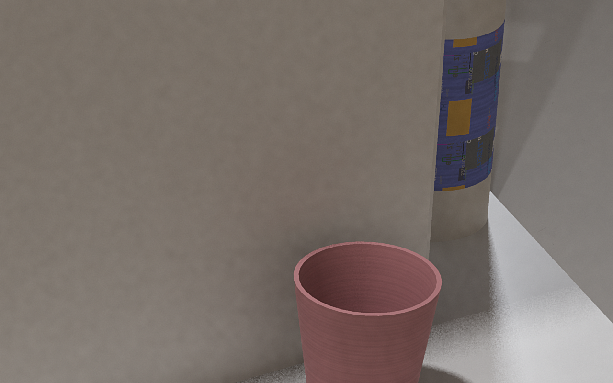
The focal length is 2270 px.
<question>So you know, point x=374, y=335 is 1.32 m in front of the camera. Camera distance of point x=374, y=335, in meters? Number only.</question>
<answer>1.32</answer>
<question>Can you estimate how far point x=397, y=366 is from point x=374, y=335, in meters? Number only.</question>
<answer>0.03</answer>
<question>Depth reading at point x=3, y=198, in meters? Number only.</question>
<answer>1.27</answer>
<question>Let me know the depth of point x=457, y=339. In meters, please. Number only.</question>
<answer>1.47</answer>
